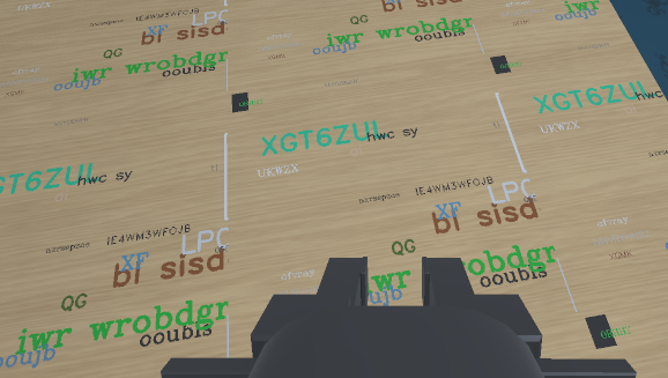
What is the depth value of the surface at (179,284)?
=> 11 inches.
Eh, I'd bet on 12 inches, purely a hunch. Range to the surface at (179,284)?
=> 11 inches.
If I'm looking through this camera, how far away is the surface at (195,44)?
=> 15 inches.
